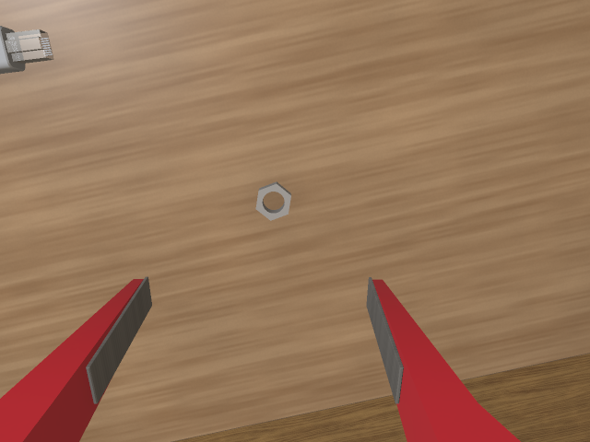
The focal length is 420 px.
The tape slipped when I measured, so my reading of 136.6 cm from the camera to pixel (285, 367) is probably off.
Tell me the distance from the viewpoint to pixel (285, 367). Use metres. 0.233 m
